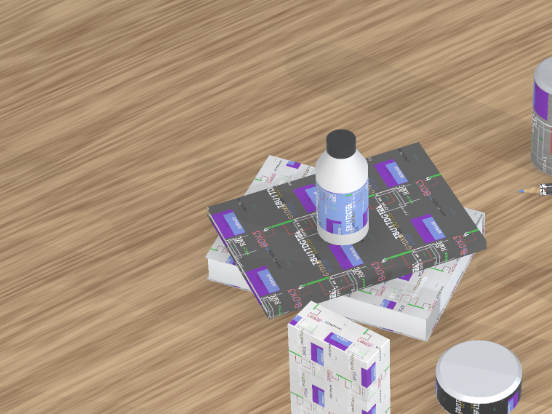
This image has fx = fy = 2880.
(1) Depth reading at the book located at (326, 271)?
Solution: 291 cm
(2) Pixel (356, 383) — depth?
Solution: 265 cm
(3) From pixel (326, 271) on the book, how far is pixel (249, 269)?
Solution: 8 cm
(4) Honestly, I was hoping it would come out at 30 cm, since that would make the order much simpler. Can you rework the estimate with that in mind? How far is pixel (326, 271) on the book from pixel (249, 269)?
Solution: 8 cm
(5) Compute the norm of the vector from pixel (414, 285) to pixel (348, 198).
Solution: 11 cm
